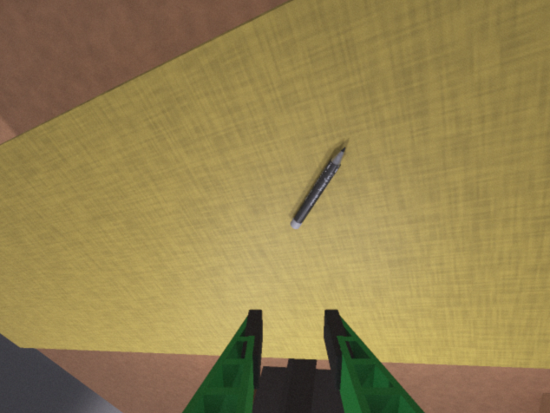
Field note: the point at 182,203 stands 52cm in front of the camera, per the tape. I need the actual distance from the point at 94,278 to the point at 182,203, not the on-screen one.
44cm
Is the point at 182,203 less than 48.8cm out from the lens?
no
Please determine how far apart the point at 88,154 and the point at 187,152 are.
20.2cm
